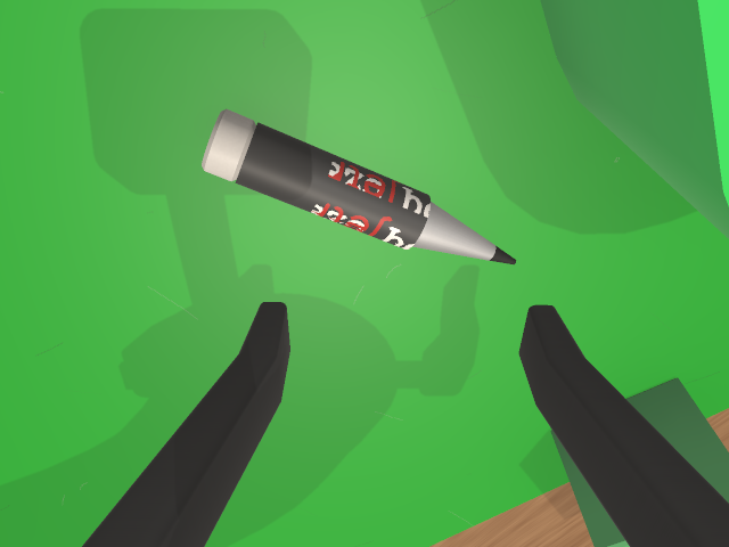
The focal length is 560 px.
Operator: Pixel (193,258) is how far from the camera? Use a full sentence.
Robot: Pixel (193,258) sits 6.6 inches from the camera.
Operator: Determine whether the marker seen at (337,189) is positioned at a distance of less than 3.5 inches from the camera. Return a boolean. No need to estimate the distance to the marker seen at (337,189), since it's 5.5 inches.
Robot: false
